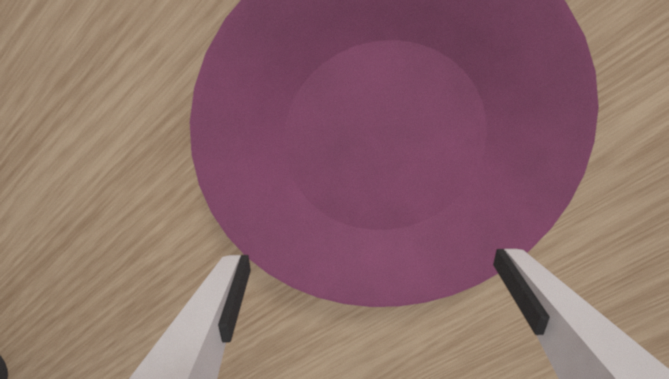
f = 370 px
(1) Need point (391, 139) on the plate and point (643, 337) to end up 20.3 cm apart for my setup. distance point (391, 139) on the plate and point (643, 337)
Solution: 21.3 cm
